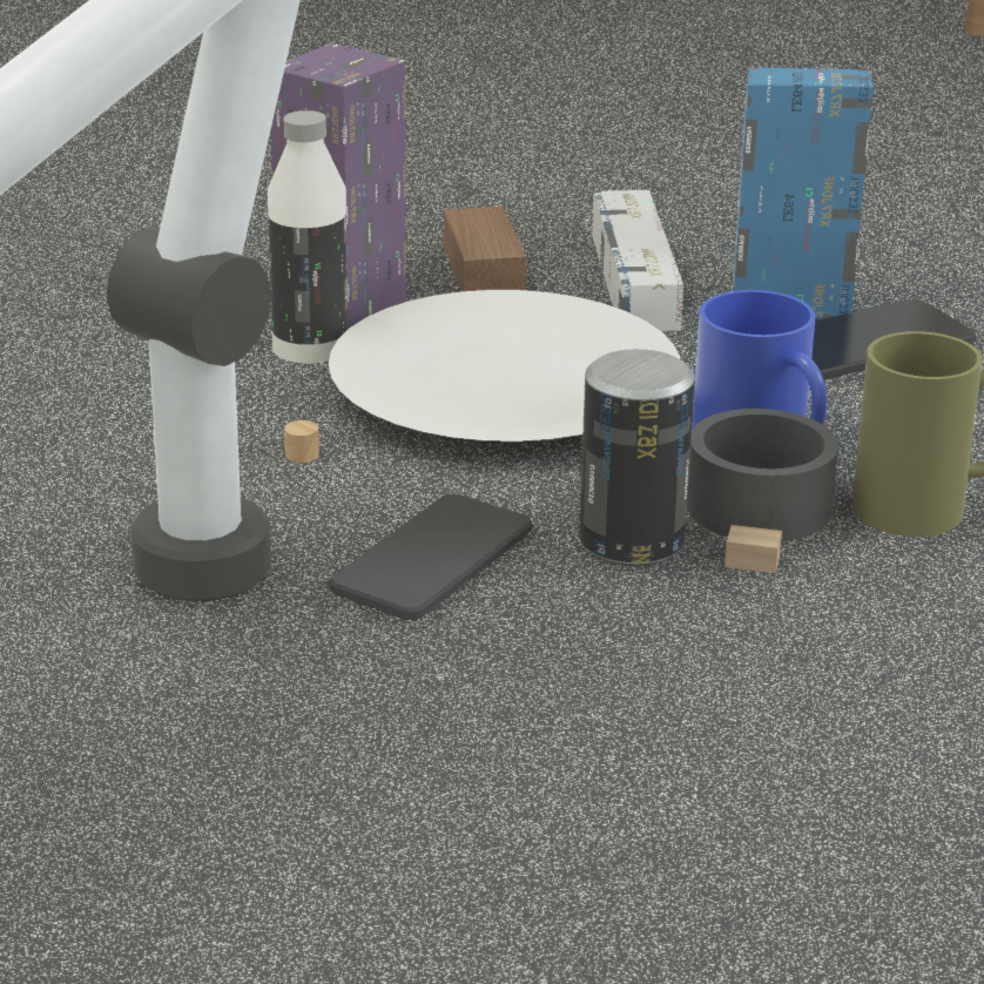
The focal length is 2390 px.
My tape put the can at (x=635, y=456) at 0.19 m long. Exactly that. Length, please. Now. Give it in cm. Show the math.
True span = 19.0 cm (from the question)
Answer: 19.0 cm
